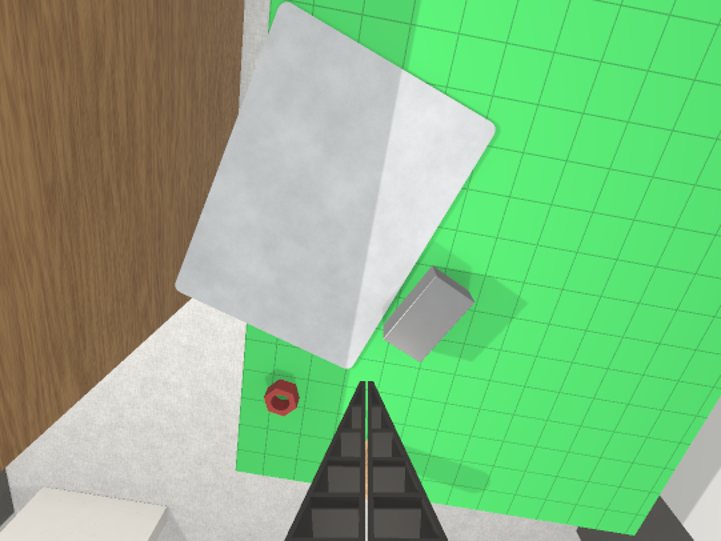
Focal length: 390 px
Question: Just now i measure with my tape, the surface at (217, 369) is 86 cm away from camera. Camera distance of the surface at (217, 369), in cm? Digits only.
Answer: 86

